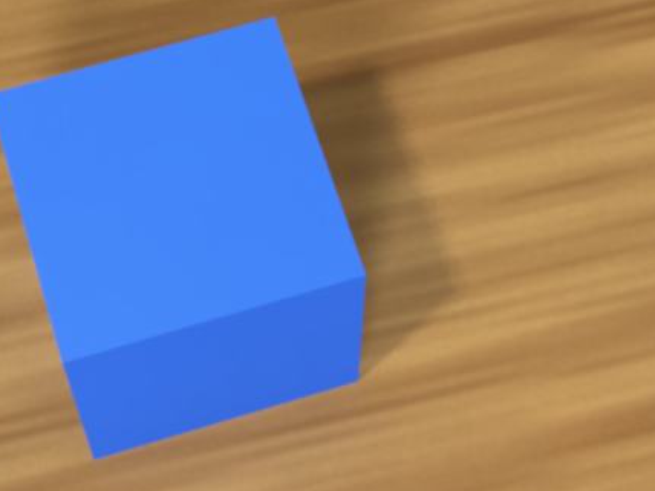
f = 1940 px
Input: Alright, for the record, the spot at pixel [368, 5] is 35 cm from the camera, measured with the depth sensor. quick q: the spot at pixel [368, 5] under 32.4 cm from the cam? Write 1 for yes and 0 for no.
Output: 0
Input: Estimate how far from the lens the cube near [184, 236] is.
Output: 28.2 cm
